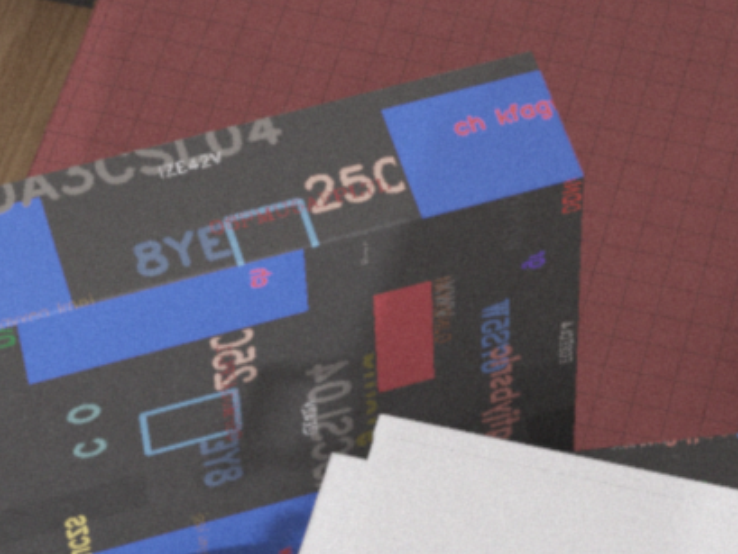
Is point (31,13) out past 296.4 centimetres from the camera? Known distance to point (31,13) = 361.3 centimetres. Yes
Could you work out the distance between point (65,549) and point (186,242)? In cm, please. The direct distance between point (65,549) and point (186,242) works out to 19.8 centimetres.
